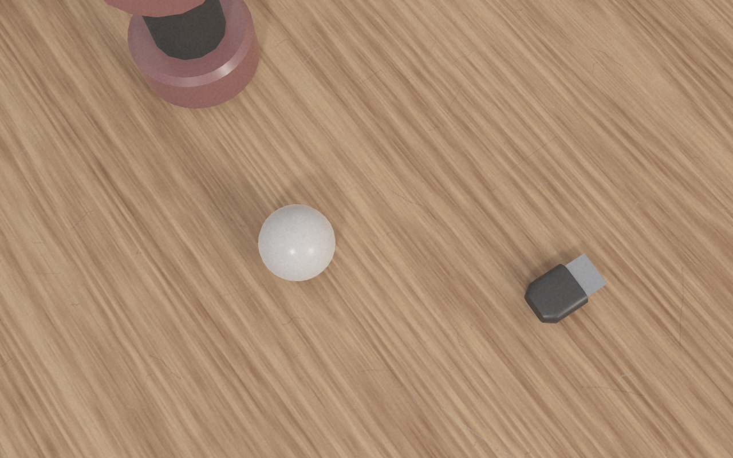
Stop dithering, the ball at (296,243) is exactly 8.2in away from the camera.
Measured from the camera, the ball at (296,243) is 8.2in away.
